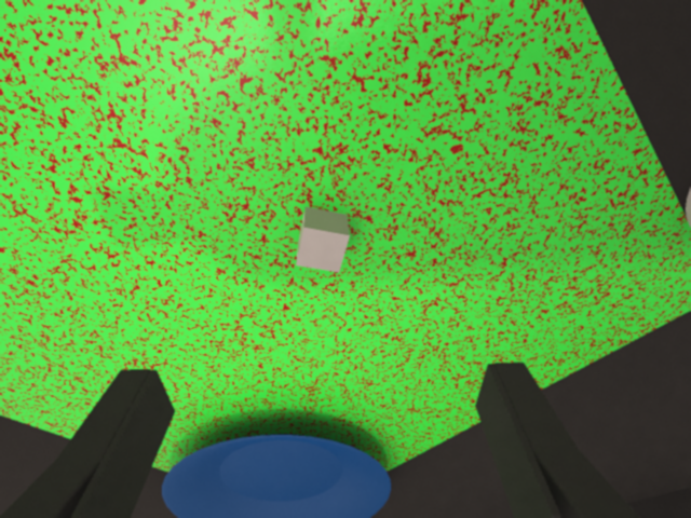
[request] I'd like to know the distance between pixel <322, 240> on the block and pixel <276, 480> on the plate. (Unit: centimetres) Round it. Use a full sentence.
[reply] As the crow flies, pixel <322, 240> on the block to pixel <276, 480> on the plate is 29 centimeters.
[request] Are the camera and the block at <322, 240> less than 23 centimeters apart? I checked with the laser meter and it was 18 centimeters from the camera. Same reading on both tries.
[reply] Yes.
